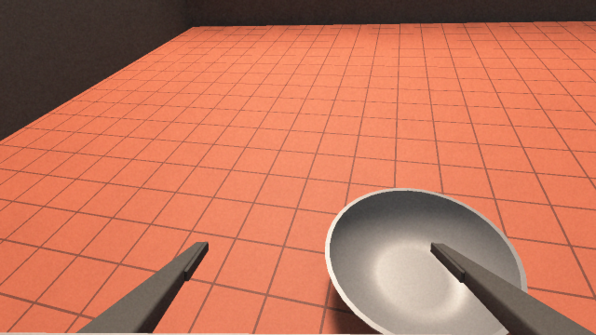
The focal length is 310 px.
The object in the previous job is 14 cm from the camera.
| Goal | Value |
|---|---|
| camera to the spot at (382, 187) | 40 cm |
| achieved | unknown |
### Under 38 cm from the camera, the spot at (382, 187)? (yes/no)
Yes.

